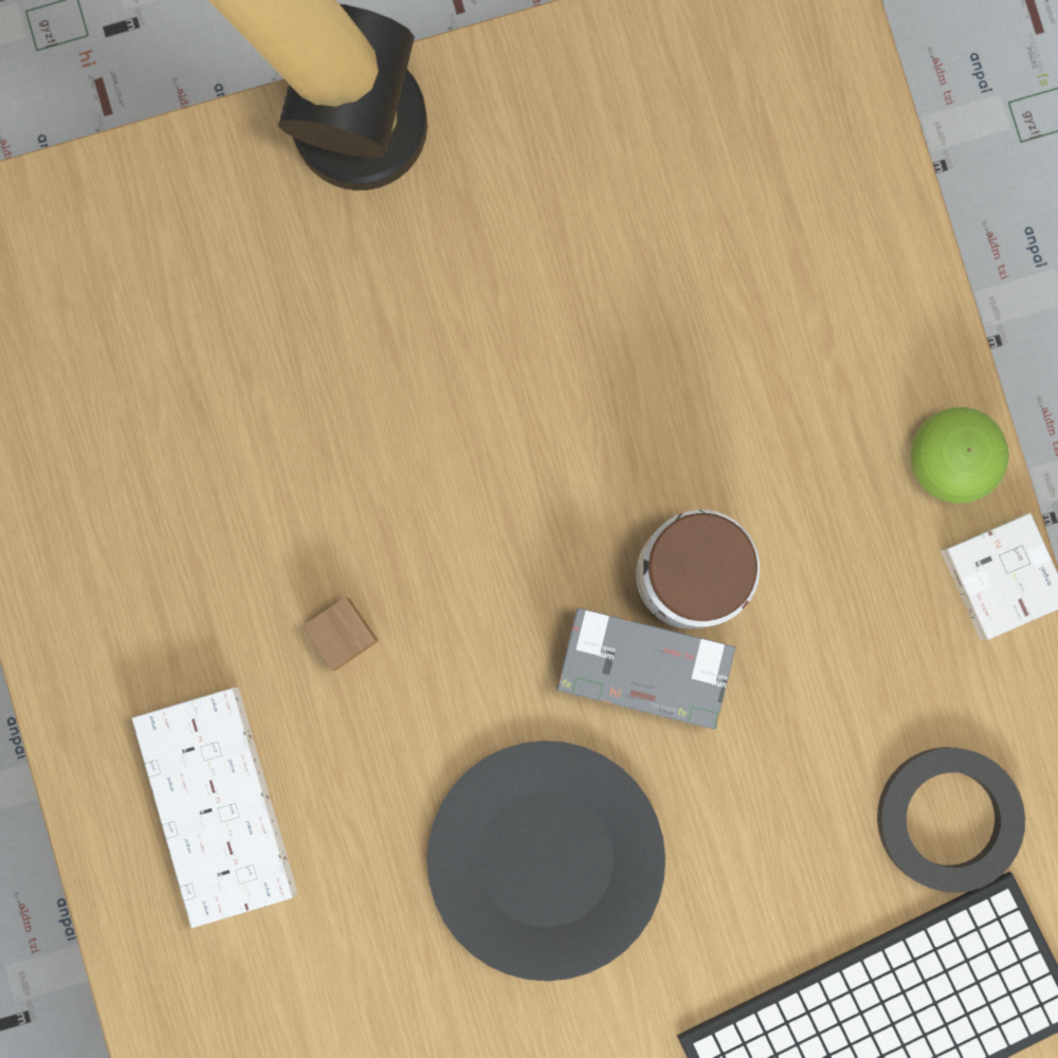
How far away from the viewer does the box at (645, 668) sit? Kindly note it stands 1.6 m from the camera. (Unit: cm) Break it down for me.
Depth = 160.0 cm (your figure)
So the depth is 160.0 cm.
